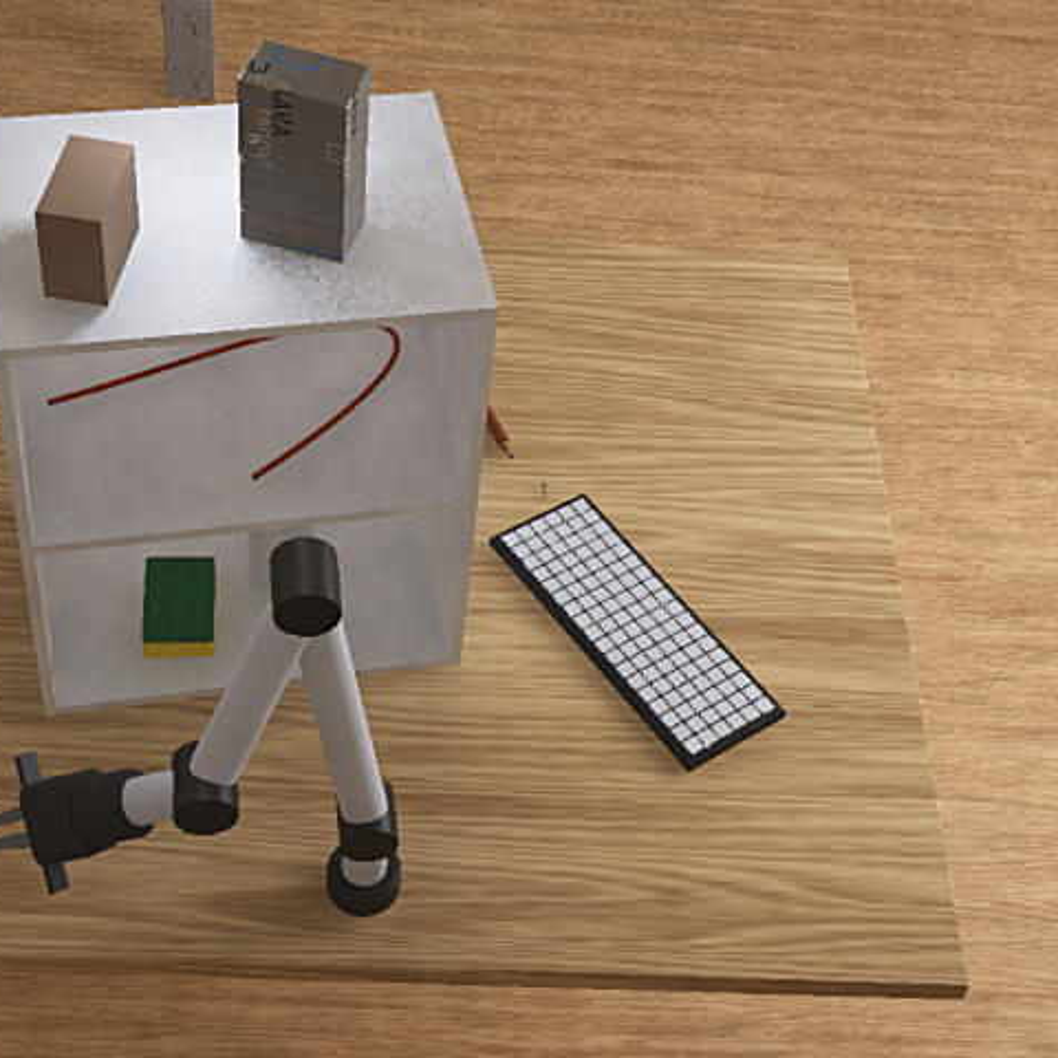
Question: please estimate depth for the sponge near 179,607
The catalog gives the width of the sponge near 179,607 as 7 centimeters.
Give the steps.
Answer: Physical size = 7.0 cm (from the question)
Edges: (144, 606), (214, 606)
Size in pixels = 214 - 144 = 70 px
Focal length ~ 2040 px
Depth = focal length * physical size / size in pixels = 2040 * 7.0 / 70 = 204.0 cm
